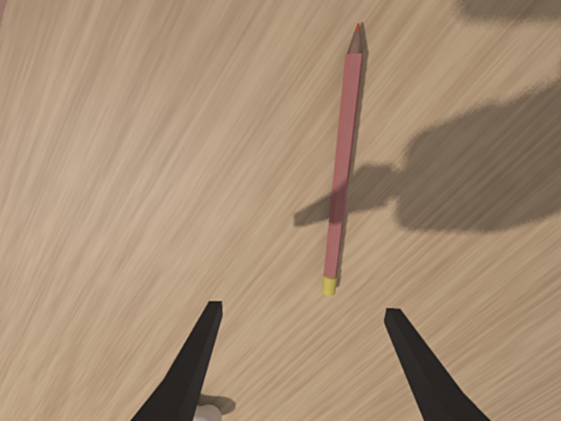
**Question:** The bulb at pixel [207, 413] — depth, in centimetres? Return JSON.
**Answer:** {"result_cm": 21.3}

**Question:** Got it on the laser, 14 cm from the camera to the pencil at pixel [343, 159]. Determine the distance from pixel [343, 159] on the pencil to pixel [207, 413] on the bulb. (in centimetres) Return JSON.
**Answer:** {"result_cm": 21.7}

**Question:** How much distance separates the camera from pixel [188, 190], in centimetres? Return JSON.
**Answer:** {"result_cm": 15.5}

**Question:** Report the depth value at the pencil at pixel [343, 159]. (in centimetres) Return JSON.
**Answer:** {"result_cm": 14}

